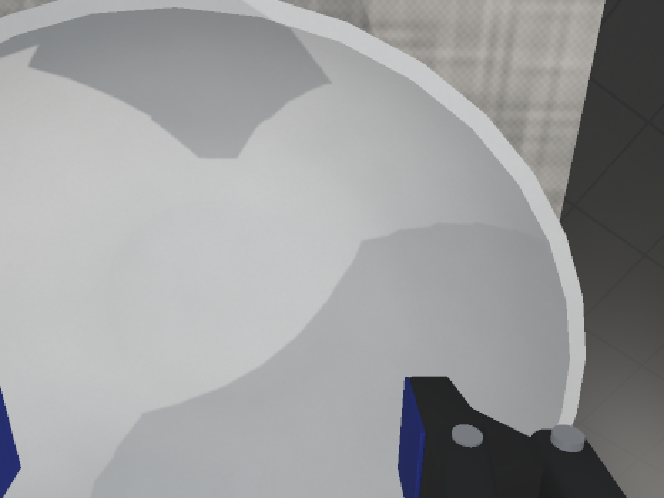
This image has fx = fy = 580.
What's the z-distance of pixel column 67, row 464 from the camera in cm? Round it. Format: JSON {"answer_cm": 15}
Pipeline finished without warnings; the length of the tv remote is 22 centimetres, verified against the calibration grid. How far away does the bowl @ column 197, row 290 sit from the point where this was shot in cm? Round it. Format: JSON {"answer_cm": 15}
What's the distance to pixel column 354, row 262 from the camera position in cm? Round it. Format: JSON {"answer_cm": 15}
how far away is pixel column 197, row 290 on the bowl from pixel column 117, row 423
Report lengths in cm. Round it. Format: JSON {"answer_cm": 5}
